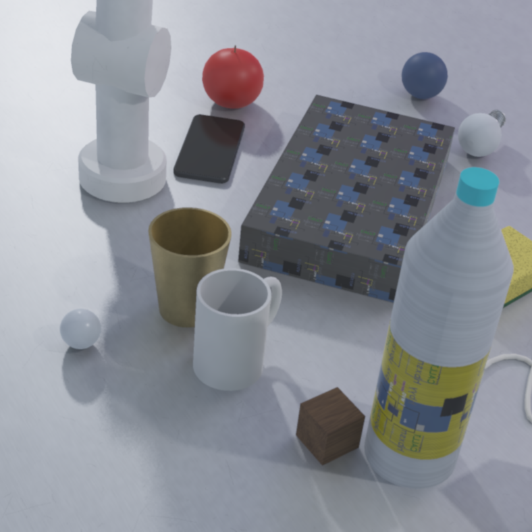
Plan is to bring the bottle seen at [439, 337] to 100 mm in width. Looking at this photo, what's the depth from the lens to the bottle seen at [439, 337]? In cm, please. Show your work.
Actual size ≈ 8.5 cm
Edge pixels: (392, 312), (492, 342)
Apparent size = sqrt((492 - 392)^2 + (342 - 312)^2) = 104 px
Focal length ≈ 1040 px
Distance = focal length * actual size / apparent size = 1040 * 8.5 / 104 = 85.0 cm
